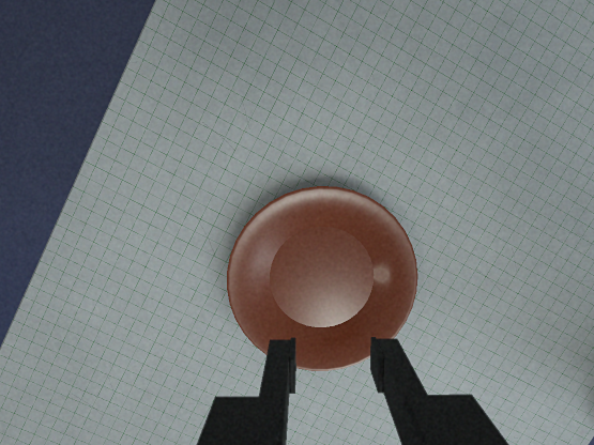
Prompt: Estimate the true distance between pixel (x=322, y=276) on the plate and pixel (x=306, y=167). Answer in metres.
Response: roughly 0.103 m

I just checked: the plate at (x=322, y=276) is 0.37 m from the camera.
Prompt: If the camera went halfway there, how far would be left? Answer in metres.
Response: 0.185 m

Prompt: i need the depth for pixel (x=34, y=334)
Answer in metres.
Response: roughly 0.376 m

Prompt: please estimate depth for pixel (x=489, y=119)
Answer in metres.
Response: roughly 0.356 m

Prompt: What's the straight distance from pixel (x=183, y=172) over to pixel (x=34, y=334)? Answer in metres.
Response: roughly 0.211 m

